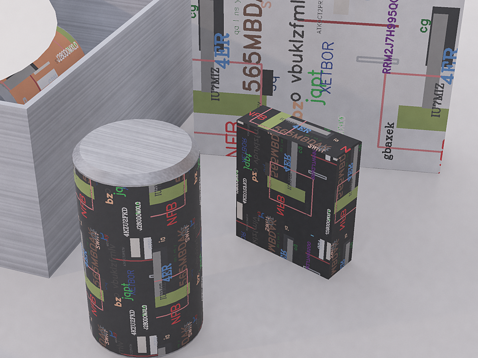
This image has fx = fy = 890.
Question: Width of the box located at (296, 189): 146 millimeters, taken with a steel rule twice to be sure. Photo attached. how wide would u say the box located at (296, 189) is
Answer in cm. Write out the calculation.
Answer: Actual span = 14.6 cm (given)
So the width is 14.6 cm.
